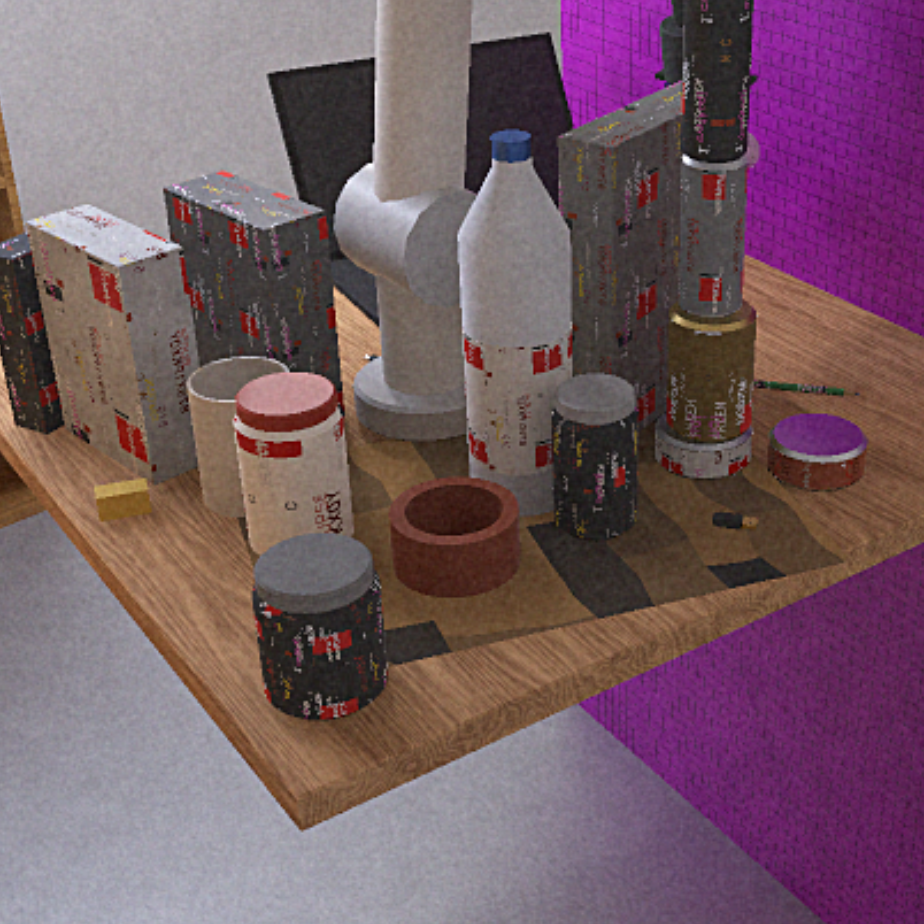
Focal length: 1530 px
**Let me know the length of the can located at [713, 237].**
I make the can located at [713, 237] about 5.1 inches.

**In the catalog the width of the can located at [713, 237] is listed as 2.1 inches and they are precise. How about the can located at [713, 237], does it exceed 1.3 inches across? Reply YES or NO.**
YES

